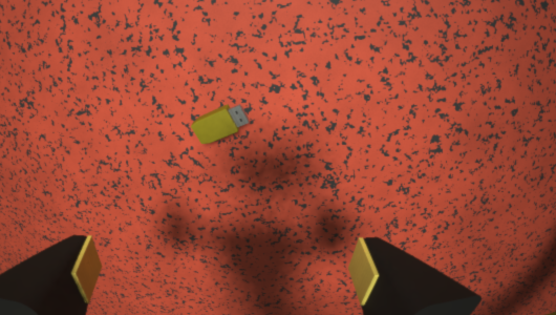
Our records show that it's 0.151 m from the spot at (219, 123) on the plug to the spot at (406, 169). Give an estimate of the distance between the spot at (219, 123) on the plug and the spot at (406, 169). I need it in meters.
0.151 m
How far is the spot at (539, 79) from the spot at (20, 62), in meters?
roughly 0.431 m
